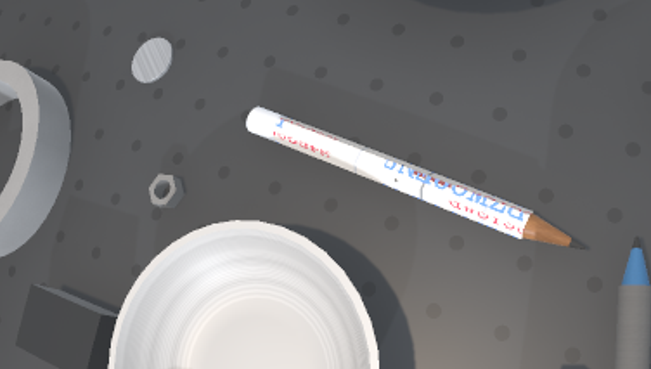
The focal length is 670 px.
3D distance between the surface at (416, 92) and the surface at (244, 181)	78 mm
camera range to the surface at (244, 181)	275 mm
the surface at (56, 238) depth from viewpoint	306 mm
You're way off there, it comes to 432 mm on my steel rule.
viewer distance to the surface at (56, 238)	432 mm
